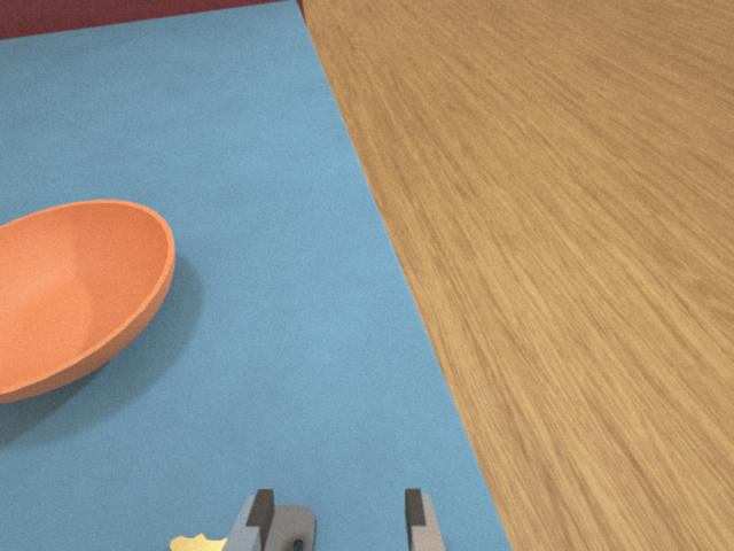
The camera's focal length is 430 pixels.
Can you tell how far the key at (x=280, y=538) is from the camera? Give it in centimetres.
15.4

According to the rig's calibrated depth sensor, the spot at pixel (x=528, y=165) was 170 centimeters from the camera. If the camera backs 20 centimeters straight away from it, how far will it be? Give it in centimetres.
190

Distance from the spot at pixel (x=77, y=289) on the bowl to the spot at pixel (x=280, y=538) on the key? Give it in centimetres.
19

